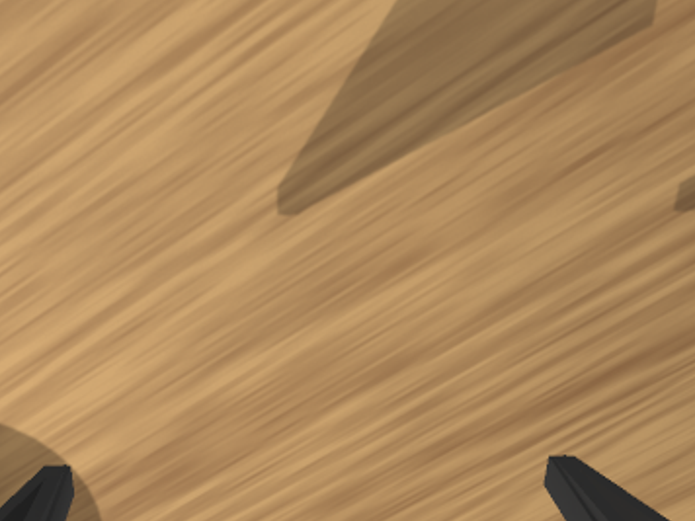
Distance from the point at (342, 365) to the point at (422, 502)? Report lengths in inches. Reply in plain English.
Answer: 2.2 inches
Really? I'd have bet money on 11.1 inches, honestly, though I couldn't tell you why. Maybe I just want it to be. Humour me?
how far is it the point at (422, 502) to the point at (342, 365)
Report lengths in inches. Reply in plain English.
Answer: Looks like 2.2 inches.
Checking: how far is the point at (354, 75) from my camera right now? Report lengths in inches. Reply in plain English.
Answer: About 7.2 inches from the camera.
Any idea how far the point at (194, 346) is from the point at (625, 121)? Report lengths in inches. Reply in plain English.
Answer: About 5.1 inches, straight-line.
